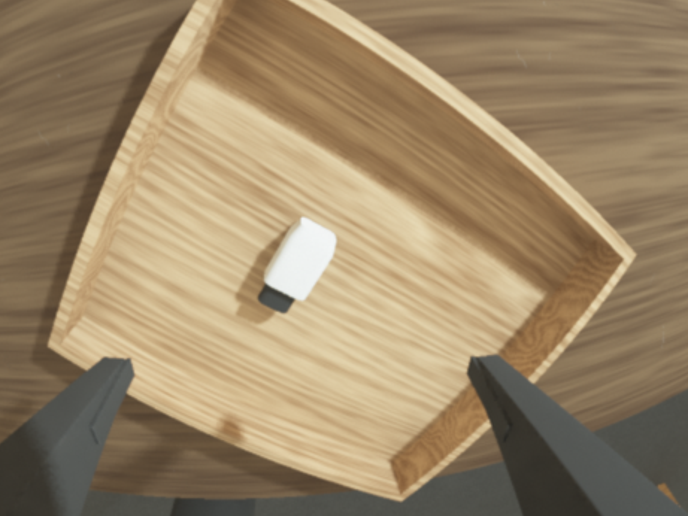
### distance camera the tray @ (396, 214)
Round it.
0.18 meters

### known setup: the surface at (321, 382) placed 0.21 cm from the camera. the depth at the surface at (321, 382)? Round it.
I think there's been a mix-up: it looks like 0.21 meters, not 0.21 cm.

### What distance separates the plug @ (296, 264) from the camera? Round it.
0.17 meters

